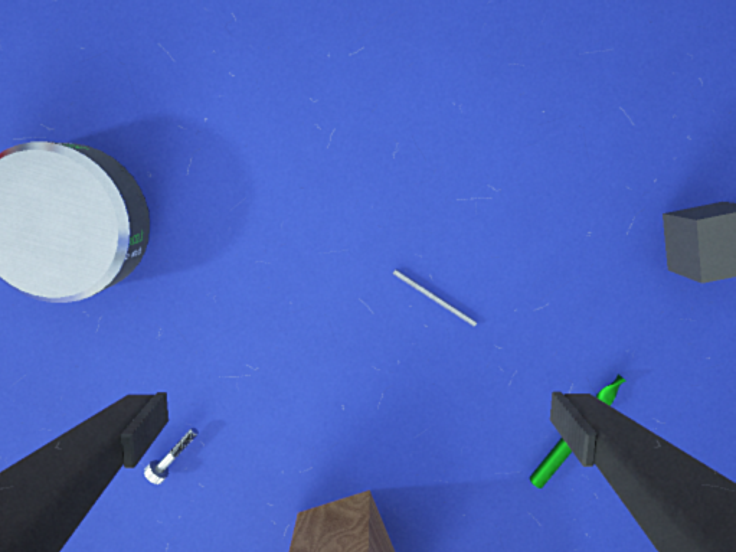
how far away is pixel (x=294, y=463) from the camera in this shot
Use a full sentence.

The depth of pixel (x=294, y=463) is 34.5 cm.

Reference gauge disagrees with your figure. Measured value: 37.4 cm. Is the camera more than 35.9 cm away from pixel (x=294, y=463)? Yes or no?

yes

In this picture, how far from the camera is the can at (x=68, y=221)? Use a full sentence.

The depth of the can at (x=68, y=221) is 30.2 cm.

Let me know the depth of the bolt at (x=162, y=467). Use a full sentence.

Seen from the camera, the bolt at (x=162, y=467) lies at a depth of 36.4 cm.

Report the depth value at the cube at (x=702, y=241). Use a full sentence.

Along the camera's viewing axis, the cube at (x=702, y=241) is 29.9 cm out.

